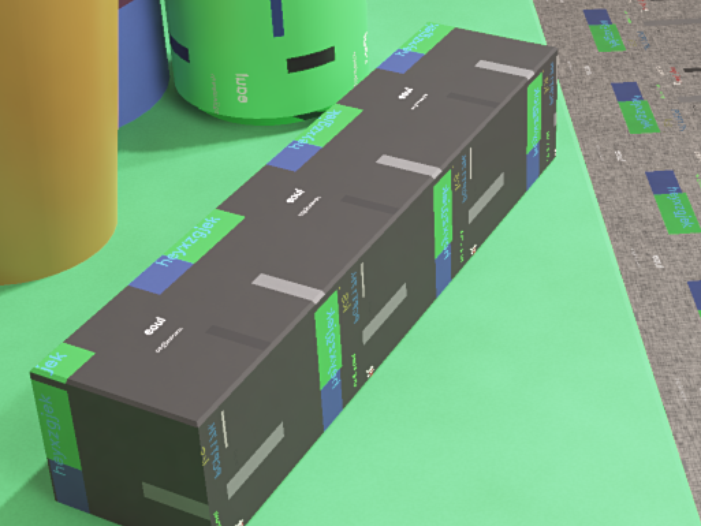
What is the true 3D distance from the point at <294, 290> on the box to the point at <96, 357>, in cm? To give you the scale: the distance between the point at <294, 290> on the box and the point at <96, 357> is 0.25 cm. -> That 0.25 cm doesn't fit this picture. I'd estimate 4.8 cm.
